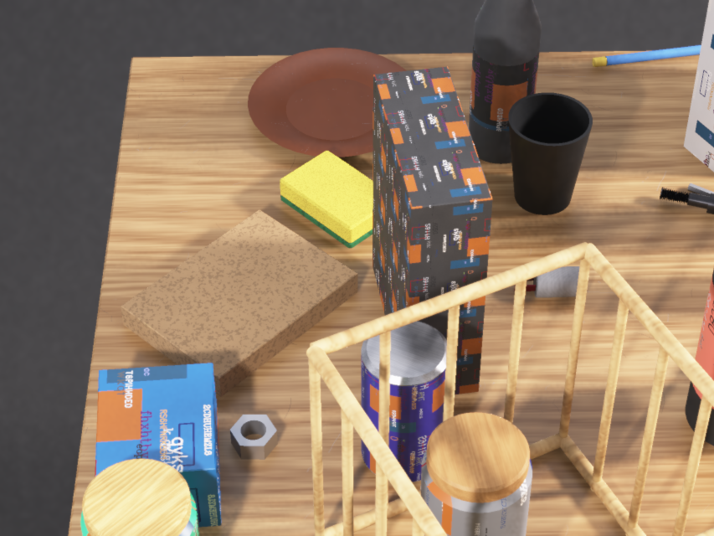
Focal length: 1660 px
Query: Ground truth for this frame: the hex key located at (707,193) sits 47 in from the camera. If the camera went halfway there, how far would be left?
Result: 23.5 in
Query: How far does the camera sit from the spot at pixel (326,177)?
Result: ~46.6 in
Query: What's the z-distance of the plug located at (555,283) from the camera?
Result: ~43.8 in
